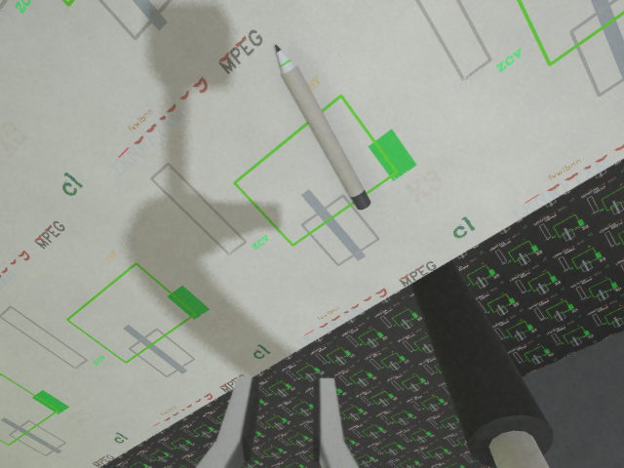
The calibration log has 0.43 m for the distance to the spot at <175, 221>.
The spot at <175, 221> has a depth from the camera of 0.43 m.
